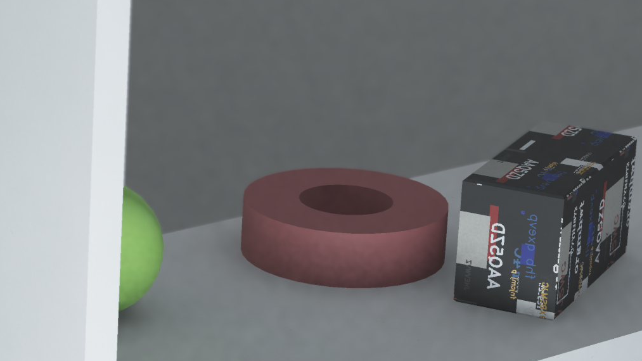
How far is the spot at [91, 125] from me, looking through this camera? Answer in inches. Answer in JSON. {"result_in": 31.1}
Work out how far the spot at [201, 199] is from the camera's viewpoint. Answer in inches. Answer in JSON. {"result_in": 153.5}
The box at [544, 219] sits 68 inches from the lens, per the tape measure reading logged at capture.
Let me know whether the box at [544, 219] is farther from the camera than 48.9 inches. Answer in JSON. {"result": true}
